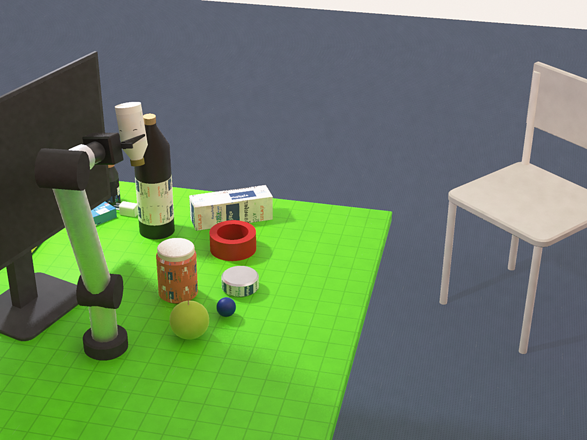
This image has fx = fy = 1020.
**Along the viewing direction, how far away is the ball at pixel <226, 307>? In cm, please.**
~220 cm.

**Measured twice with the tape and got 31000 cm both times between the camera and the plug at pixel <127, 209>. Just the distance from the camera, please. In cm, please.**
Roughly 259 cm. The 31000 cm figure must have the wrong number or unit.

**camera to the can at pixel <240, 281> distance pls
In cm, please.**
~229 cm.

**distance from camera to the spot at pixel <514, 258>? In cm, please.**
~395 cm.

